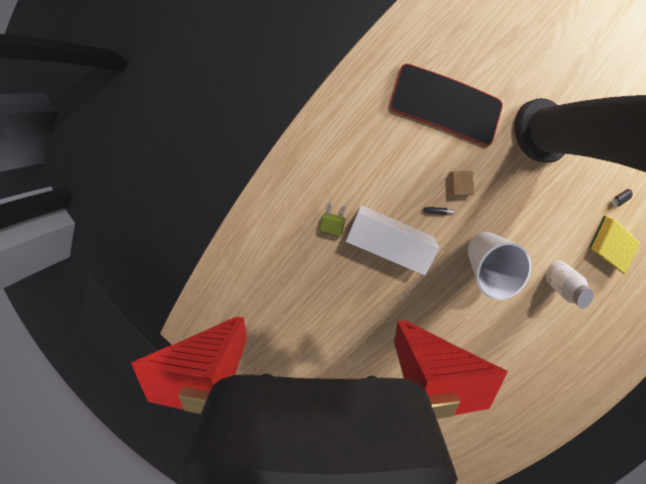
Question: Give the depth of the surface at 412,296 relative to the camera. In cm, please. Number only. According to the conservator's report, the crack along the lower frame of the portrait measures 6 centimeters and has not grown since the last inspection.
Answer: 42

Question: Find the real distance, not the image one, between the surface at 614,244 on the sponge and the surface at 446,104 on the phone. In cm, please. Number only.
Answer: 34.5

